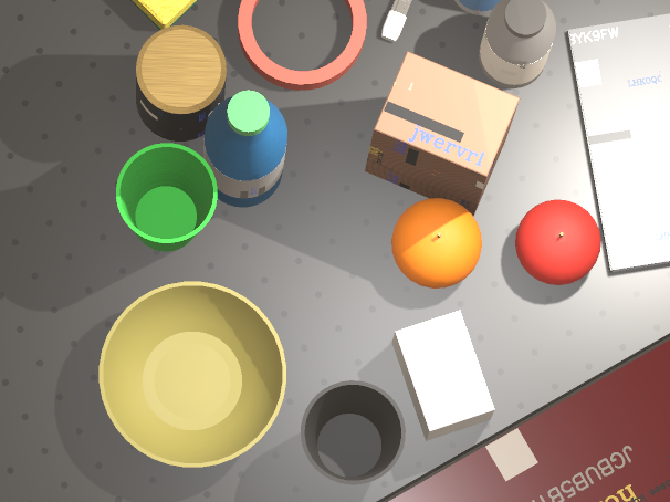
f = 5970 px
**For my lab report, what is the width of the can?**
0.2ft

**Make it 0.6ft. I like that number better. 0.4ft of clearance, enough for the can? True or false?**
true

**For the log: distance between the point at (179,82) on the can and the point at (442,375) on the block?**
0.9ft

